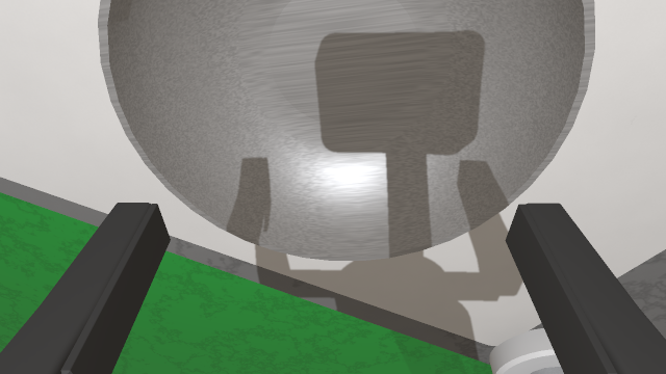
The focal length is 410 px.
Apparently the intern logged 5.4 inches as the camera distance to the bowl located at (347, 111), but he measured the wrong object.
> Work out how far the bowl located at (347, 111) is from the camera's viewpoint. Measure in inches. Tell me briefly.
I'd say 7.9 inches.
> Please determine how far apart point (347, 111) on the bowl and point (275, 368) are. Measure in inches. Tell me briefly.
roughly 73 inches
